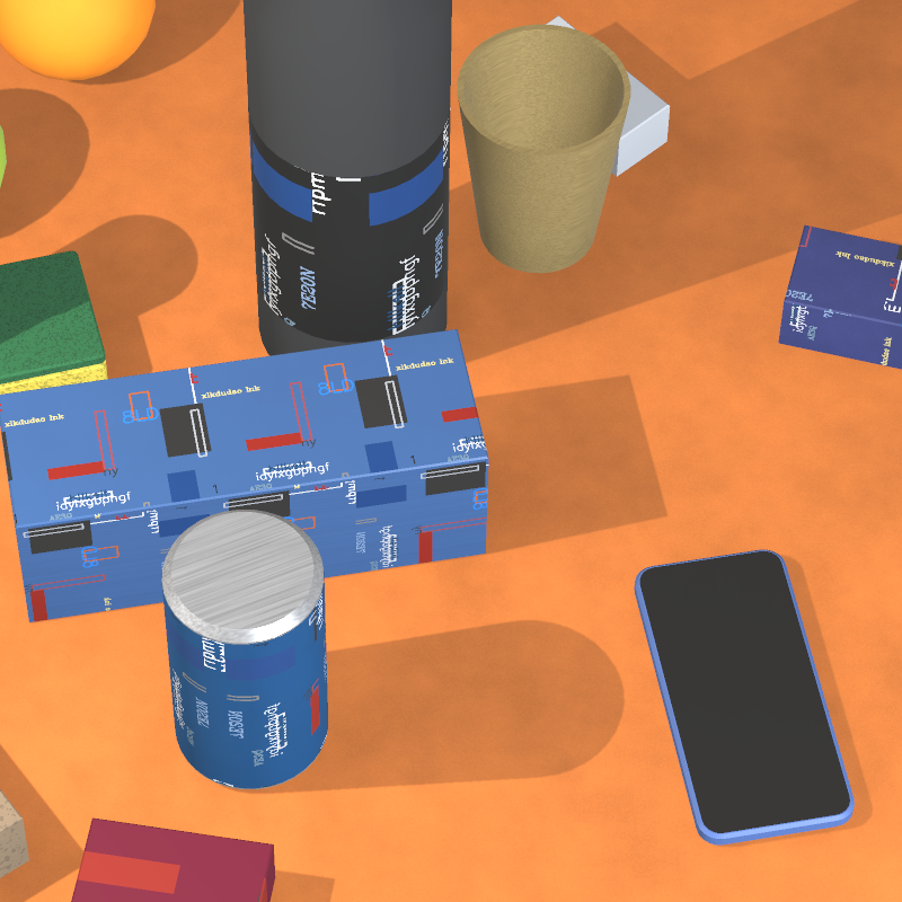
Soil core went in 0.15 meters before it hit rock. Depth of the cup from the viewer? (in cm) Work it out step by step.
True size ≈ 11.6 cm
Opposite edges: (500, 262), (559, 26)
Apparent size = sqrt((559 - 500)^2 + (262 - 26)^2) = 243 px
Focal length ≈ 3800 px
Depth = focal length * true size / apparent size = 3800 * 11.6 / 243 = 181.4 cm
